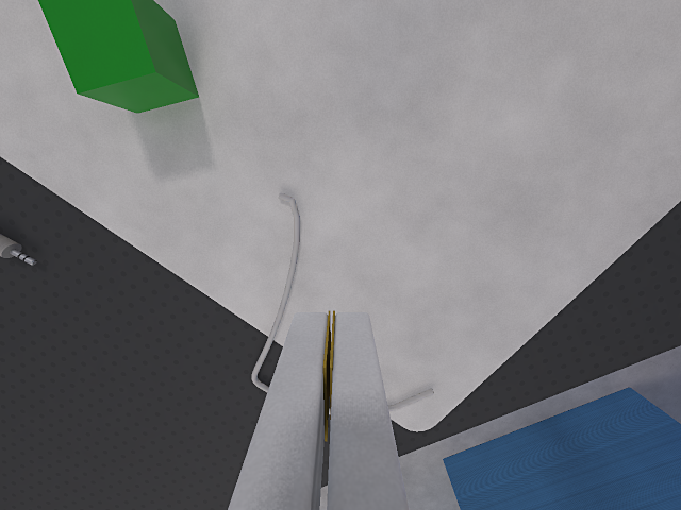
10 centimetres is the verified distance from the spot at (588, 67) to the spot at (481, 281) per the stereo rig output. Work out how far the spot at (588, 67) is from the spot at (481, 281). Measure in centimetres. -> 10 centimetres
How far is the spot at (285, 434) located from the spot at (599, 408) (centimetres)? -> around 101 centimetres
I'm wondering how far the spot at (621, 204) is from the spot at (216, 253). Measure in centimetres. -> around 19.5 centimetres
